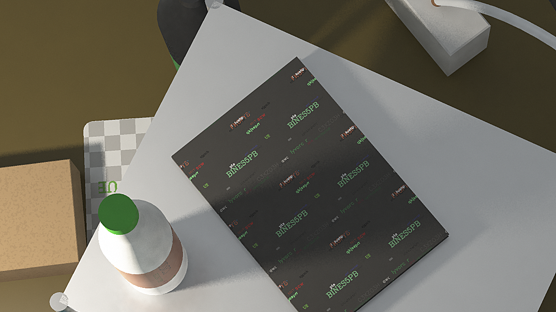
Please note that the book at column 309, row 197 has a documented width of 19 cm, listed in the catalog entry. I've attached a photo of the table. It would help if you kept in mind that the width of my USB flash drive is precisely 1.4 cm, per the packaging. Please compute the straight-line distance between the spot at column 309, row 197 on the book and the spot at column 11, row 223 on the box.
64 cm.
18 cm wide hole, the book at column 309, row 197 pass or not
Nope.
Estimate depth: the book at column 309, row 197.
201 cm.
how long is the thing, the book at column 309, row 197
28 cm.
